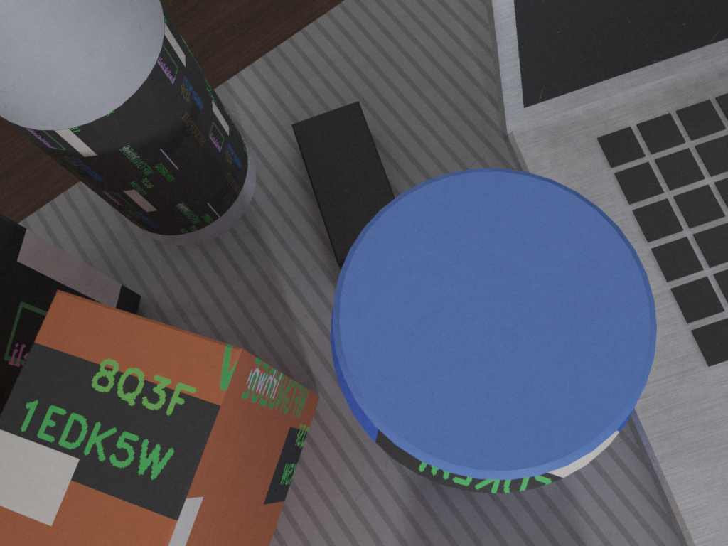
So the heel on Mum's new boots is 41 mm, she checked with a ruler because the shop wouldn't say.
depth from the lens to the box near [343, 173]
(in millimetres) 299 mm
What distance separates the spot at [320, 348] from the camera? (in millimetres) 302 mm
